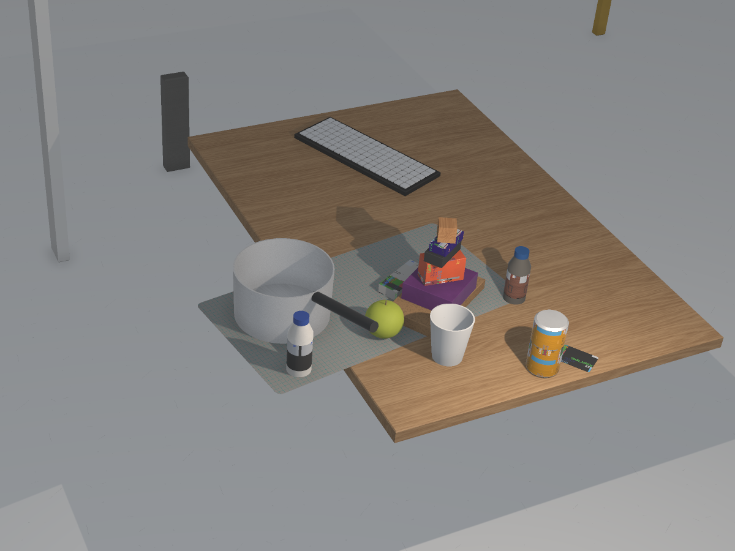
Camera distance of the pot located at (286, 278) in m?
About 2.6 m

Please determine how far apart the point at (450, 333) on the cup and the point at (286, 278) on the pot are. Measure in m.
About 0.4 m

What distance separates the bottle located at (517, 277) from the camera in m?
About 2.6 m

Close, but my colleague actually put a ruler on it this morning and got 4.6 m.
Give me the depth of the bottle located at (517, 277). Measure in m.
4.6 m

